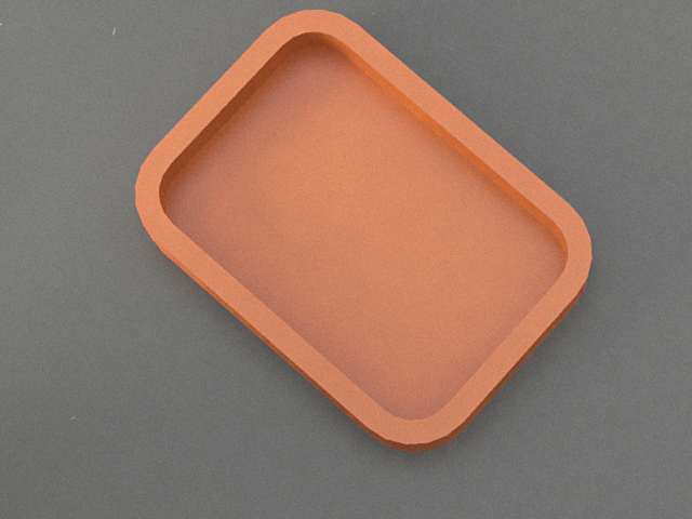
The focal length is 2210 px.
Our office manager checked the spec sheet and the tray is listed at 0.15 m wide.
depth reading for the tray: 0.801 m.
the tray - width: 0.15 m.
